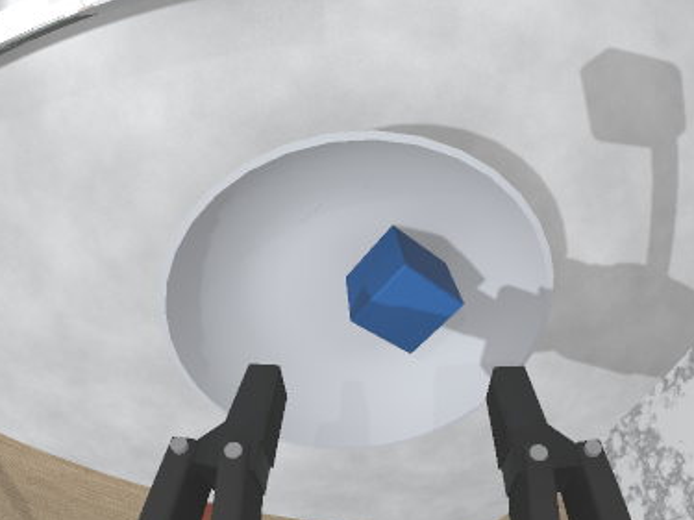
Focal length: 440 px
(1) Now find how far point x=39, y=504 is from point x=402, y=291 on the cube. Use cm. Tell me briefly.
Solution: About 270.1 cm, straight-line.
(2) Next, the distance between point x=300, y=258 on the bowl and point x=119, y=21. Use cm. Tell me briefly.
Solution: I'd say 12.7 cm.
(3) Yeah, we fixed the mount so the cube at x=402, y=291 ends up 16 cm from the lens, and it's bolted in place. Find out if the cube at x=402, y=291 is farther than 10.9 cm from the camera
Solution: Yes
